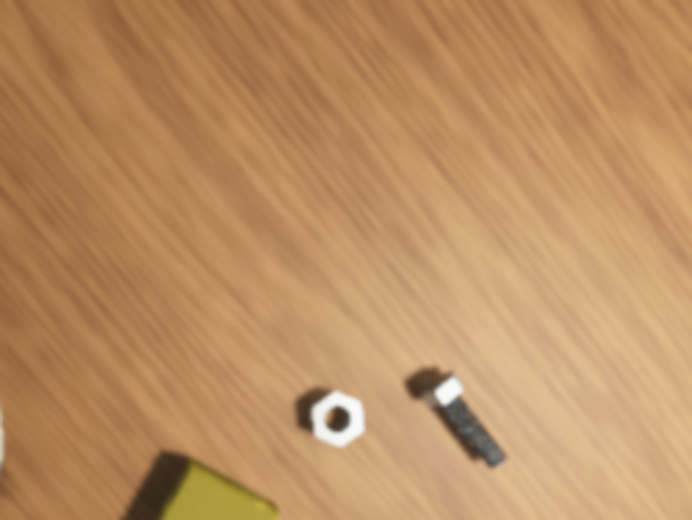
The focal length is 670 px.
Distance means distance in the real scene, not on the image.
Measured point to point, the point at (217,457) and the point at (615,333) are 15 centimetres apart.
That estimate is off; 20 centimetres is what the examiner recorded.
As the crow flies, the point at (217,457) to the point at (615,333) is 20 centimetres.
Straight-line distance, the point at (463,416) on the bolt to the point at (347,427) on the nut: 5.3 centimetres.
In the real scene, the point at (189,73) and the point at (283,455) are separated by 18 centimetres, point to point.
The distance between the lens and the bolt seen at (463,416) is 31.5 centimetres.
